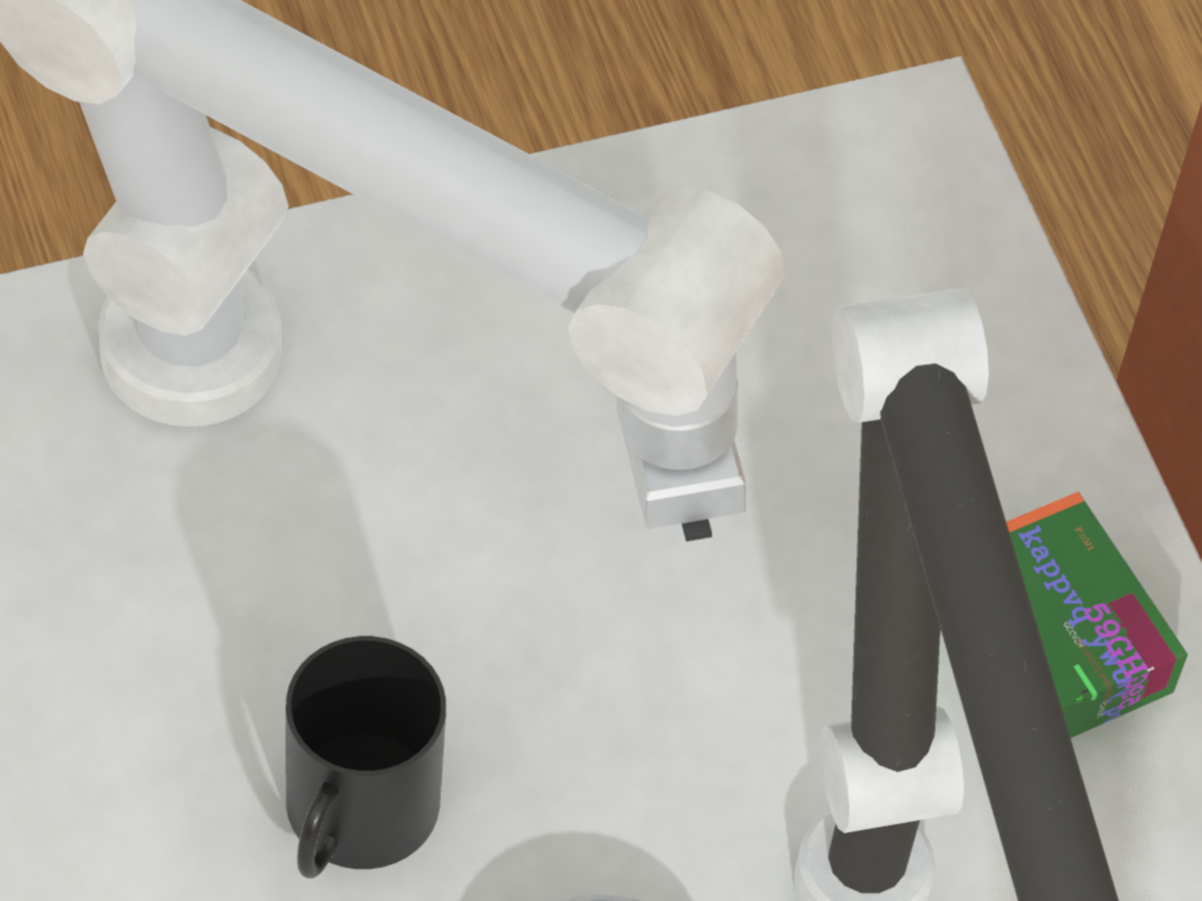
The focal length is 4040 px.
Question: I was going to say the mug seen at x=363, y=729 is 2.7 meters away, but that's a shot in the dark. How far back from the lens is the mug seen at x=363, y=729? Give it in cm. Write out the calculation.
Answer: True span ≈ 8.8 cm
Edge pixels: (285, 757), (443, 757)
Apparent span = 443 - 285 = 158 px
Depth = focal length * true span / apparent span = 4040 * 8.8 / 158 = 225.0 cm
